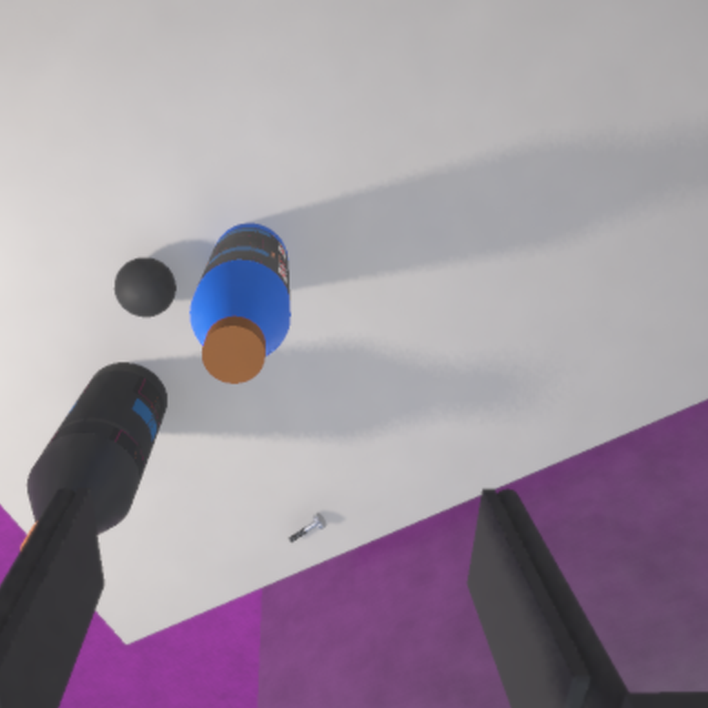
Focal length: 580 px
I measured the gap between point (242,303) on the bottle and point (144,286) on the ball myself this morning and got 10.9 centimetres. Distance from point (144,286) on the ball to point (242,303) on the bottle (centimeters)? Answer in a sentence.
I'll go with the given 10.9 centimetres.

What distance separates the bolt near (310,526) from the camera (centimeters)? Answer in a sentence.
That's 44.6 centimetres.

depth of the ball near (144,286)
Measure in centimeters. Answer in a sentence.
That's 32.6 centimetres.

